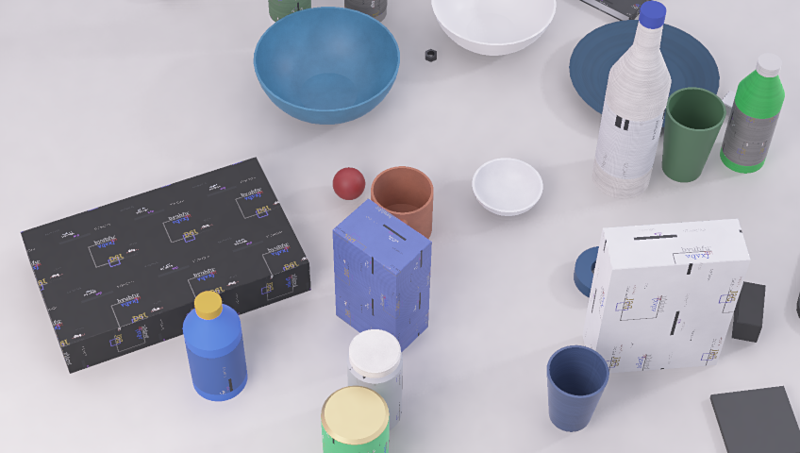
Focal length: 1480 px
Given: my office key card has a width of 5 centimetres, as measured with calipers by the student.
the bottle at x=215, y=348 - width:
6 centimetres
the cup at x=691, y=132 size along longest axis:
13 centimetres
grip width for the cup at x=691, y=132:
7 centimetres
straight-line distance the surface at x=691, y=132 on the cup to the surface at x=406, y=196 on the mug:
37 centimetres
